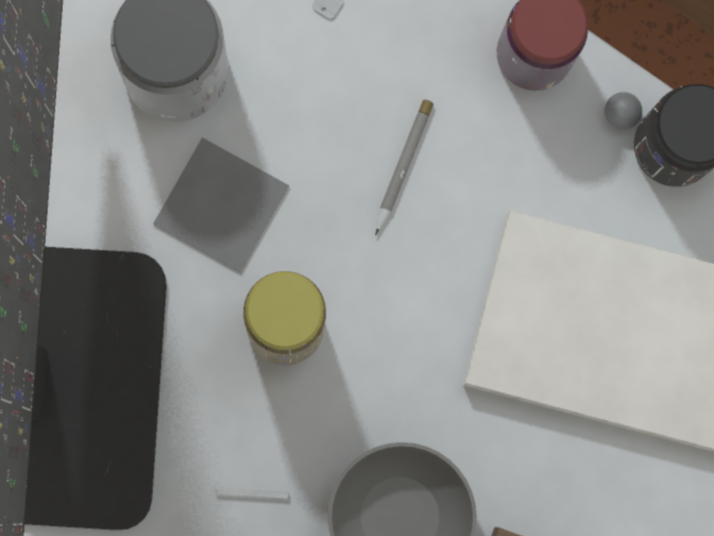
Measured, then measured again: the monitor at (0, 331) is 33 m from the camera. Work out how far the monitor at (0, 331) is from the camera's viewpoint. 33 m can't be right. It looks like about 1.37 m.
